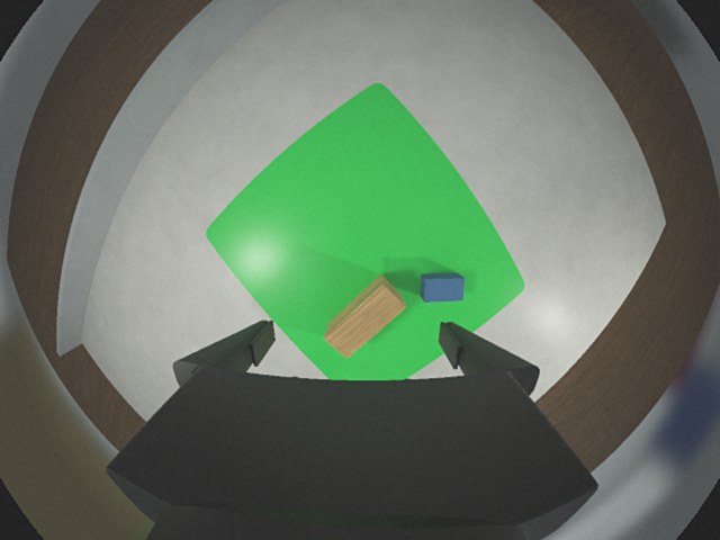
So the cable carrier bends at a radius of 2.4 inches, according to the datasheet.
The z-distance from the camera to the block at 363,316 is 13.6 inches.
